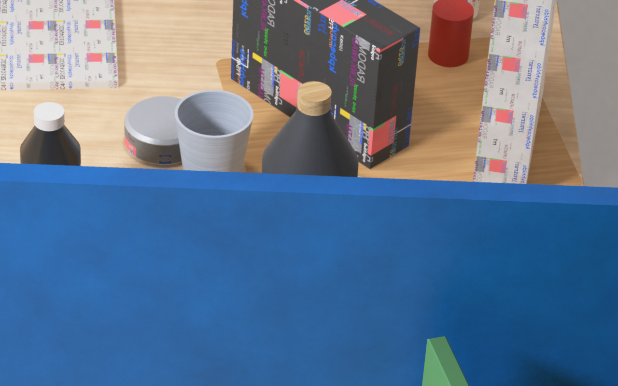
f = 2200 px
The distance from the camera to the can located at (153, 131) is 2.3 meters.
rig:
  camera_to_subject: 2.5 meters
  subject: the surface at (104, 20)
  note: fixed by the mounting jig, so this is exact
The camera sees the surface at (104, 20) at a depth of 2.5 meters.
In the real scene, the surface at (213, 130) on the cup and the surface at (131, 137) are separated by 0.1 meters, point to point.
